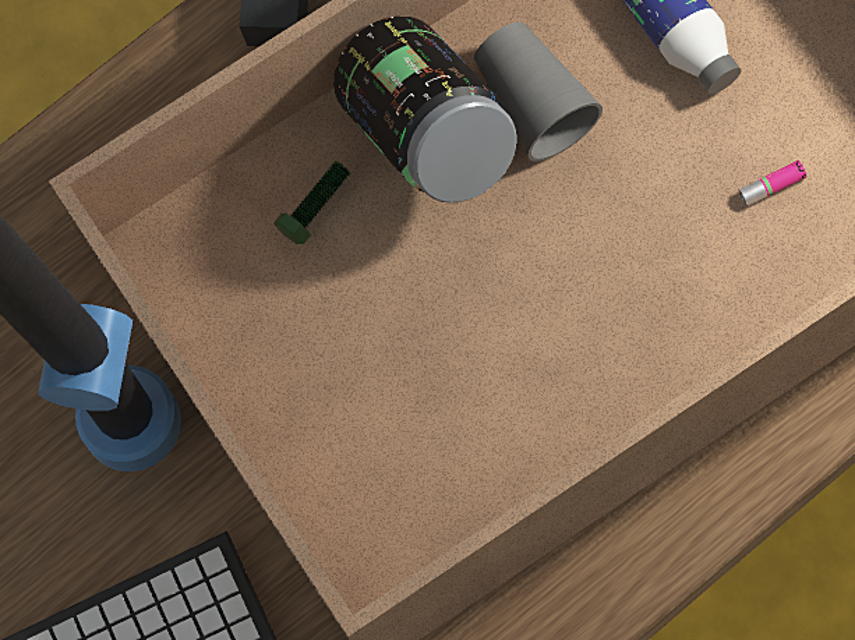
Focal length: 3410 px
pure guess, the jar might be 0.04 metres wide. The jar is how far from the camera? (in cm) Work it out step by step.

Physical size ~ 8.7 cm
Edge pixels: (381, 151), (469, 68)
Size in pixels = sqrt((469 - 381)**2 + (151 - 68)**2) = 121 px
Distance from the camera = focal length * physical size / size in pixels = 3410 * 8.7 / 121 = 245.2 cm
